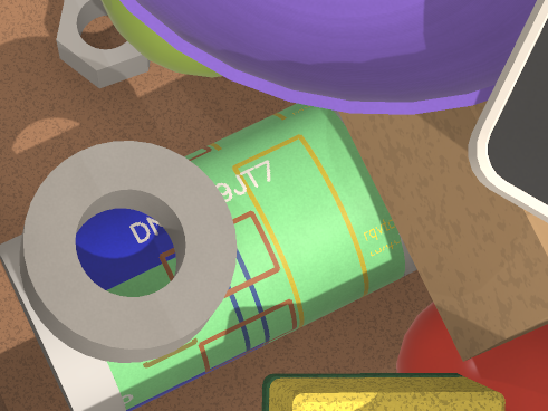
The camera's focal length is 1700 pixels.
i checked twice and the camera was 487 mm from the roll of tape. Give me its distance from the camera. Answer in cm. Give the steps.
Distance ≈ 48.7 cm, as given
So the depth is 48.7 cm.
